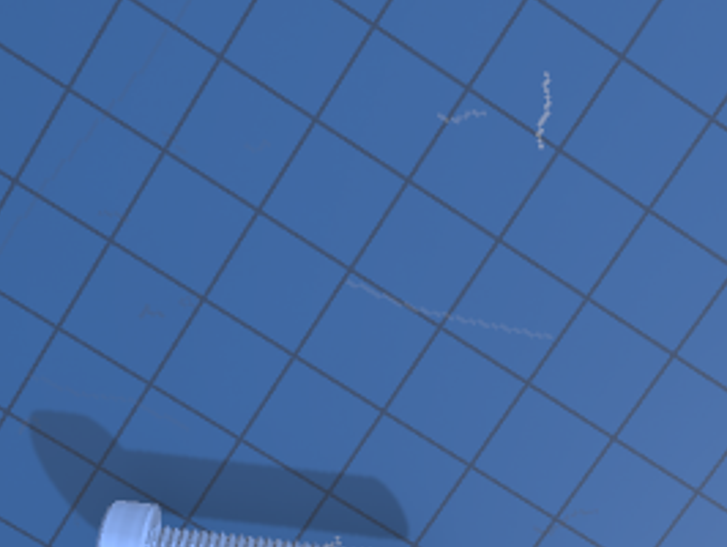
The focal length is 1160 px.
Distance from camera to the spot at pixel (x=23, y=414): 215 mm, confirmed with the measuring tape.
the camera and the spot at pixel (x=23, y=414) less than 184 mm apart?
No

